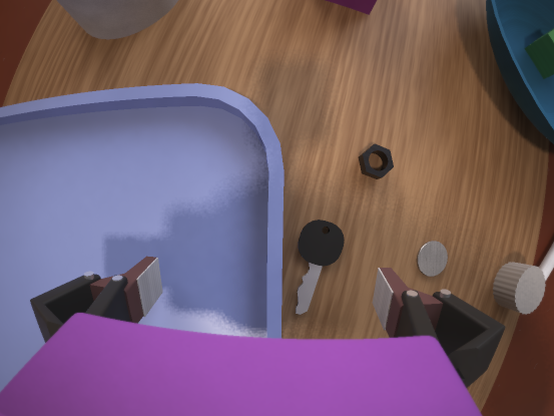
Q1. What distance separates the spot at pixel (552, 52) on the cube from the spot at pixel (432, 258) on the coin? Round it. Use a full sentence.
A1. Between the spot at pixel (552, 52) on the cube and the spot at pixel (432, 258) on the coin, the distance is 7 in.

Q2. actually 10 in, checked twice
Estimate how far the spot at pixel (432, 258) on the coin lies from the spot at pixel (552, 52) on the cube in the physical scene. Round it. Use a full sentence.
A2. Measured point to point, the spot at pixel (552, 52) on the cube and the spot at pixel (432, 258) on the coin are 10 in apart.

